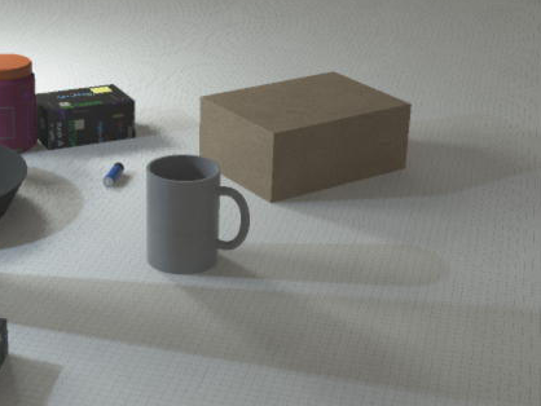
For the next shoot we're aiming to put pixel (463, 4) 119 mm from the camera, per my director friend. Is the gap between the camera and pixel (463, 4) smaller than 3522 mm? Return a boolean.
True

